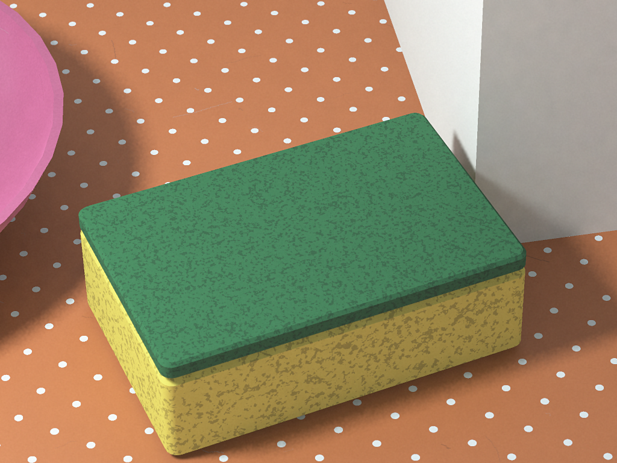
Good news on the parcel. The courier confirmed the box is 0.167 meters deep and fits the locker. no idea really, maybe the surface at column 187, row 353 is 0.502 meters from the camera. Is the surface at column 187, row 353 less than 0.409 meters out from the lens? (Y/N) N
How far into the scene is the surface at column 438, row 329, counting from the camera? 0.662 meters or so.
